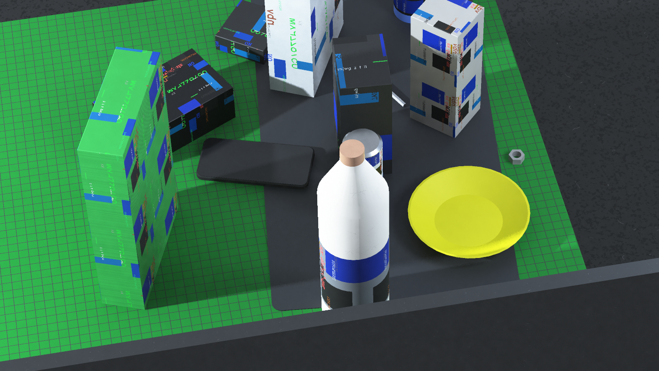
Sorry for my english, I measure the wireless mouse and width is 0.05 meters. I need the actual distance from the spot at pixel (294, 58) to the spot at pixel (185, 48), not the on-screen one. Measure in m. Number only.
0.2
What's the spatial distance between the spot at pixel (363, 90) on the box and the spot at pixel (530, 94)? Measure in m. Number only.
1.13
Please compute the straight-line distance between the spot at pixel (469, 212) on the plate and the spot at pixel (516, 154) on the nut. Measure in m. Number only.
0.13
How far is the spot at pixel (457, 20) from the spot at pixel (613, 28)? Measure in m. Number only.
1.2
